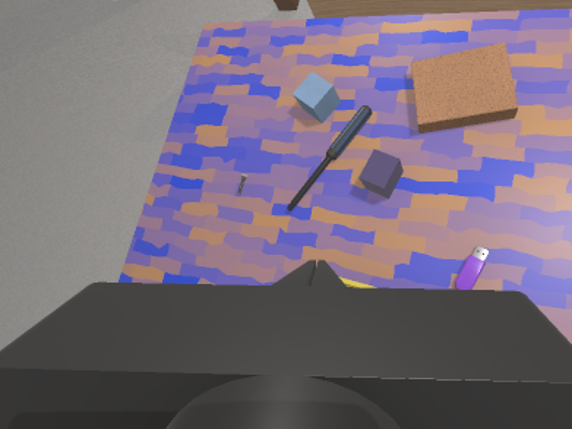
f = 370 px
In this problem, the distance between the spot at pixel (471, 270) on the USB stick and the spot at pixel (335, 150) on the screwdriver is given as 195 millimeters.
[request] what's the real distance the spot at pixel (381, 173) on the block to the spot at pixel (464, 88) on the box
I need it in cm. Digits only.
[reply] 12.9
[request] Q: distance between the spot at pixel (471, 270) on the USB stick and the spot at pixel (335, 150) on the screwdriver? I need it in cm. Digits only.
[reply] 19.5
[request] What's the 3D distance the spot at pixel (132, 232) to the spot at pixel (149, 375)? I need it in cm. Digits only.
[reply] 183.9
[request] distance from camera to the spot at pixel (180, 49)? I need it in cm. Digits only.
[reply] 199.4
